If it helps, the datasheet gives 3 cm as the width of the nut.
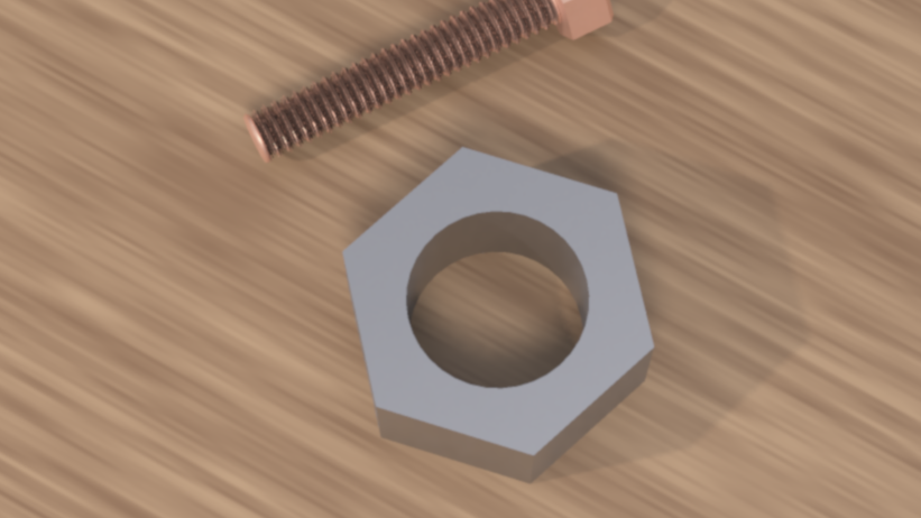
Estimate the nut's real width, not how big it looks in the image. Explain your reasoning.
True span ~ 3.0 cm (given)
No estimate is needed, so the answer is 3.0 cm.
